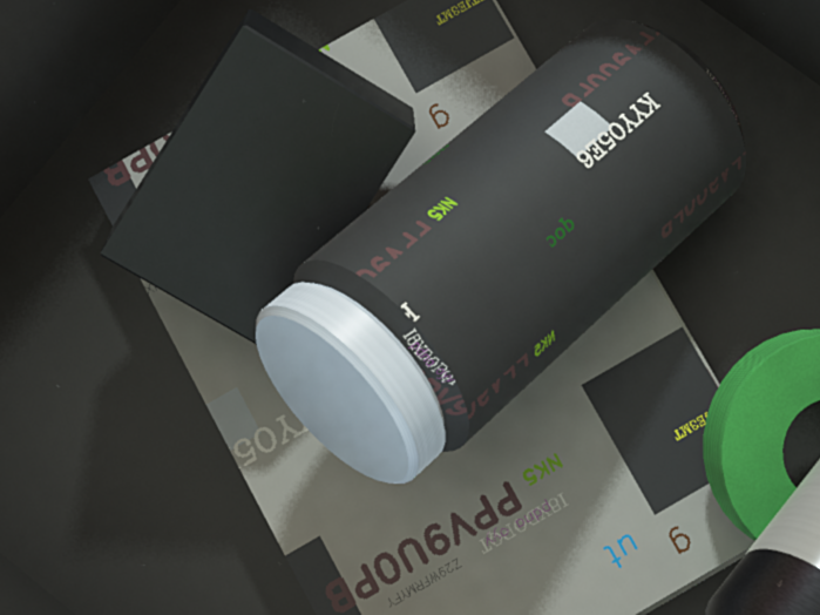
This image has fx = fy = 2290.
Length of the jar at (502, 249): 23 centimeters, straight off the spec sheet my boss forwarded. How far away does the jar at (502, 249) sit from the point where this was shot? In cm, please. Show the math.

Real span ≈ 23.0 cm (from the question)
Endpoints: (302, 421), (716, 76)
Span in the image = √((716 − 302)² + (421 − 76)²) = 539 px
Distance from the camera = focal length × real span ÷ span in the image = 2290 × 23.0 ÷ 539 = 97.7 cm
